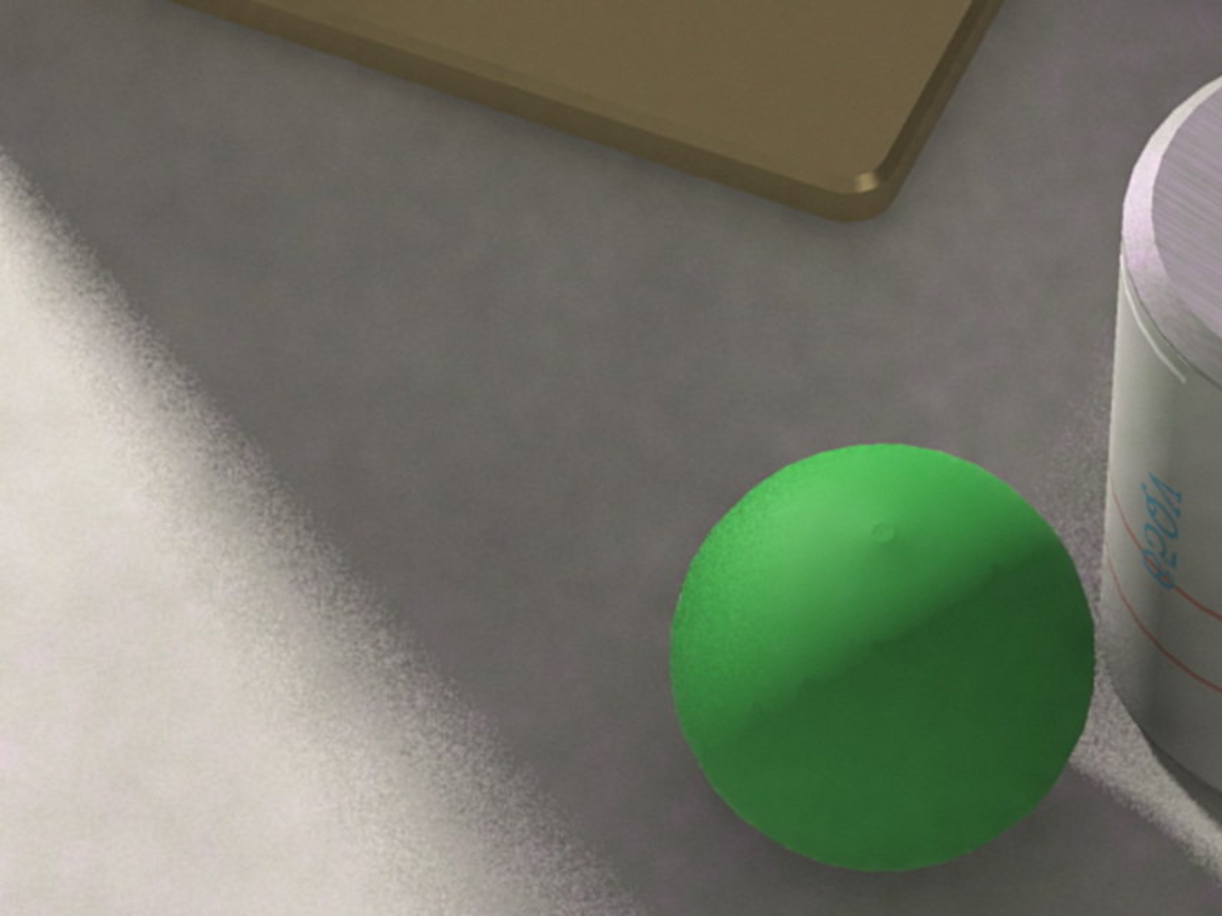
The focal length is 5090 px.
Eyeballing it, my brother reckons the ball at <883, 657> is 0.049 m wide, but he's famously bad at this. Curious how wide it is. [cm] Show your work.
Distance ≈ 78.5 cm
Endpoints: (733, 809), (1033, 508)
Apparent size = √((1033 - 733)² + (809 - 508)²) = 425 px
Actual size = distance · apparent size / focal length = 78.5 · 425 / 5090 = 6.6 cm
